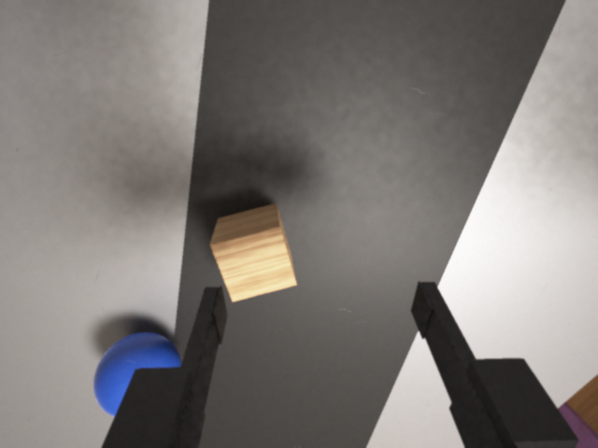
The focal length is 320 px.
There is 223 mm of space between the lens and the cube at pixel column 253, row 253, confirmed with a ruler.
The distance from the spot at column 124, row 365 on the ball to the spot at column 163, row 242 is 97 mm.
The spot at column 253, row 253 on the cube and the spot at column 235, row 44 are 140 mm apart.
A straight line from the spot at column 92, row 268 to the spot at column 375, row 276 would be 243 mm long.
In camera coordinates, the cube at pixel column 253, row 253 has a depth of 223 mm.
